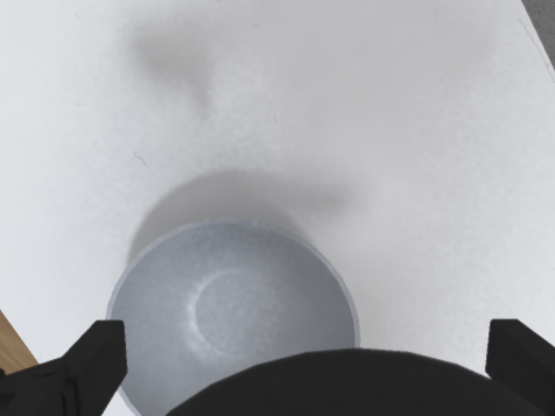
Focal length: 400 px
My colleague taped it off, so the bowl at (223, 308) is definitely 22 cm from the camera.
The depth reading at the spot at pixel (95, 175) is 21.3 cm.
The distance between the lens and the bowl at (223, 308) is 22 cm.
